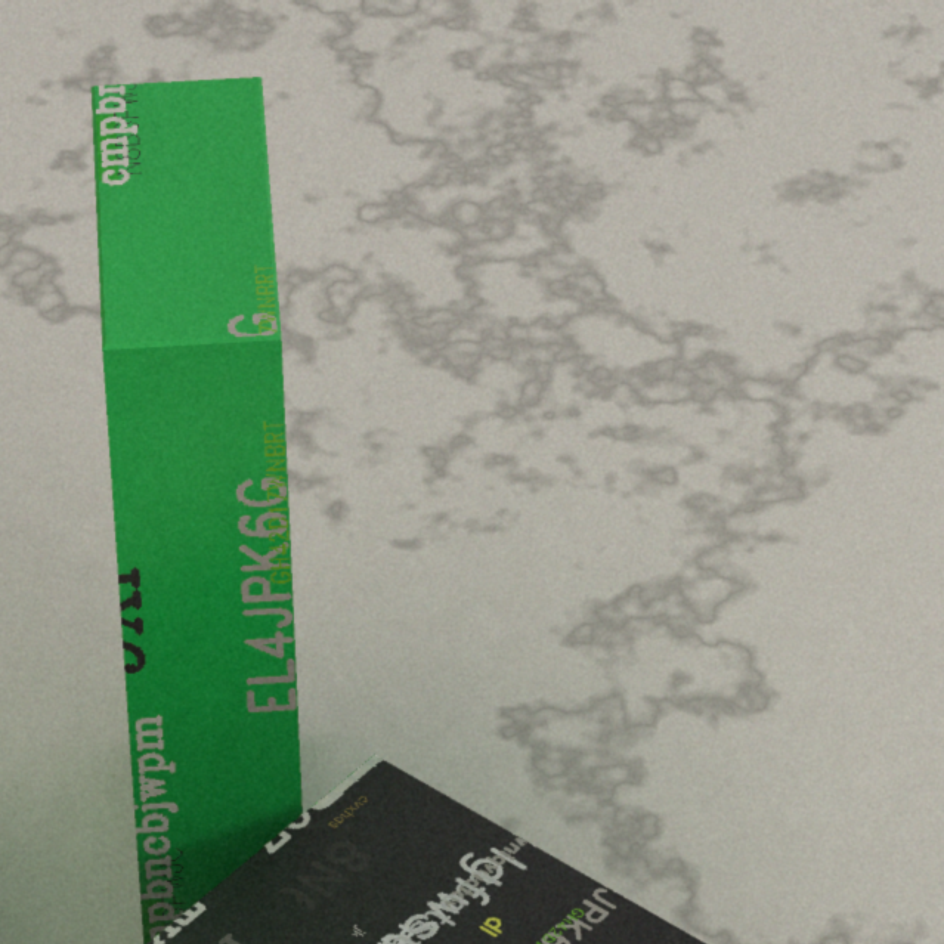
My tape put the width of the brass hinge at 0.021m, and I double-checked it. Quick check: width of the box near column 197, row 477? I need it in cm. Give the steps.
Distance from the camera ≈ 127.7 cm
Edge pixels: (114, 516), (288, 506)
Size in the image = √((288 - 114)² + (516 - 506)²) = 174 px
Focal length ≈ 6340 px
Physical size = distance from the camera × size in the image / focal length = 127.7 × 174 / 6340 = 3.5 cm
